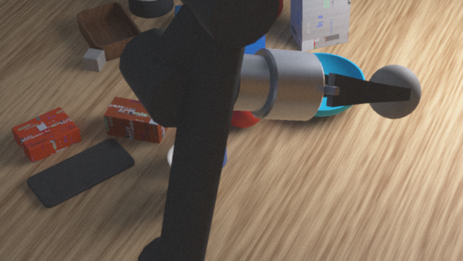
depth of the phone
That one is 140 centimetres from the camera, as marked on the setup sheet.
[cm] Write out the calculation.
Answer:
Depth ≈ 140.0 cm (given)
No estimate is needed, so the answer is 140.0 cm.
